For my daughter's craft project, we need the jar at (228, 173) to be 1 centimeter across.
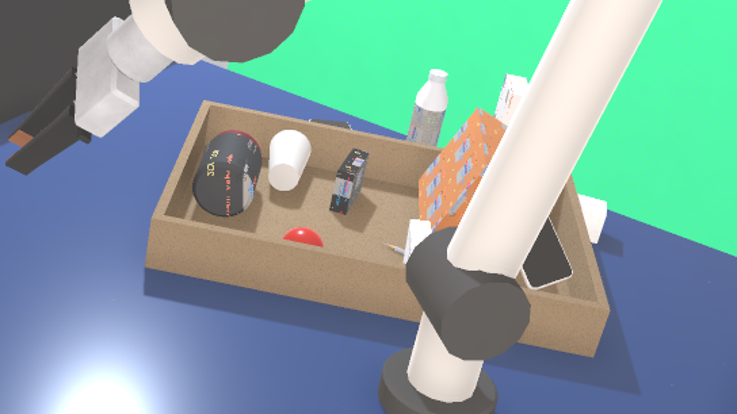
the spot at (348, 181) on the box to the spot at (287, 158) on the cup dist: 10 centimeters.
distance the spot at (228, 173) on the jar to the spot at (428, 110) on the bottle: 46 centimeters.
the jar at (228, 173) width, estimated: 9 centimeters.
